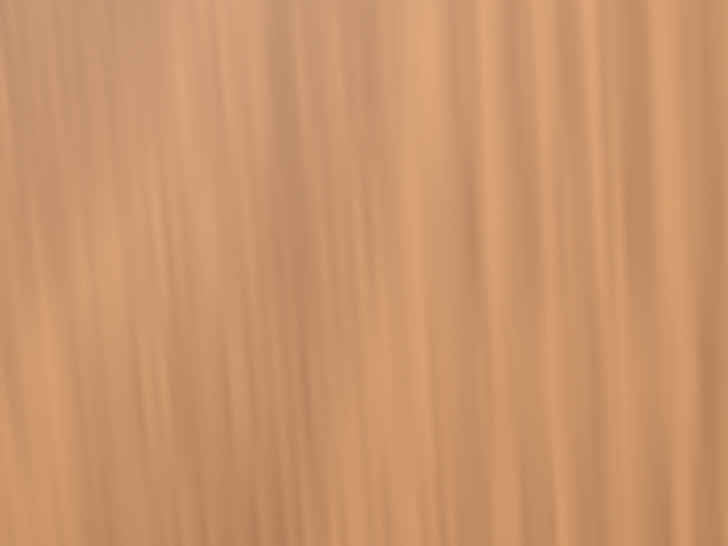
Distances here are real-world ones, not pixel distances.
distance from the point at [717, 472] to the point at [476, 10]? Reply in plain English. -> Straight line: 7.5 centimeters.
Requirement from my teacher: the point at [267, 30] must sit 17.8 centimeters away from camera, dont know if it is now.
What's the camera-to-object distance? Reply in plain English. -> Around 18.2 centimeters.
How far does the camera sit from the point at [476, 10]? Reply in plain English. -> Estimated at 17.9 centimeters.
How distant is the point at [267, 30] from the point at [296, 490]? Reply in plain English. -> Roughly 6.9 centimeters in a straight line.
